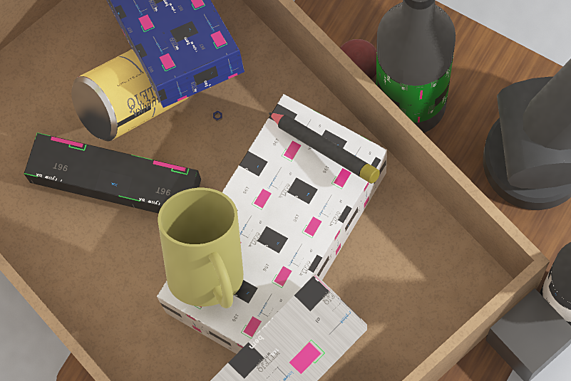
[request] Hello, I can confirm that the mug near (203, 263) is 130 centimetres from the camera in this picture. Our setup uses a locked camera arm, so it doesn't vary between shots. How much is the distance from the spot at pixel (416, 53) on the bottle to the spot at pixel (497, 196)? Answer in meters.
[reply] It comes to 0.22 m.
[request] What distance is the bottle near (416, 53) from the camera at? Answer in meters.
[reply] The depth is 1.31 m.
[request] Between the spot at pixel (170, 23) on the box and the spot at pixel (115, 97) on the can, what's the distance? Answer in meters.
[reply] Straight line: 0.09 m.
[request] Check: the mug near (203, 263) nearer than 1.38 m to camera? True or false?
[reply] true
